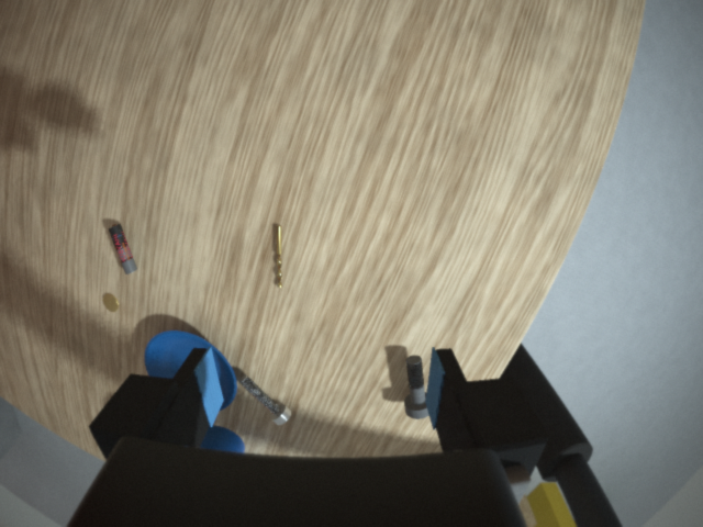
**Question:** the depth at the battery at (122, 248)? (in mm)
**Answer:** 301

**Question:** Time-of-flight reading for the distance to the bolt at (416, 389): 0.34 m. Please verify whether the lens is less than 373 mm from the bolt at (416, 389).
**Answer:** yes

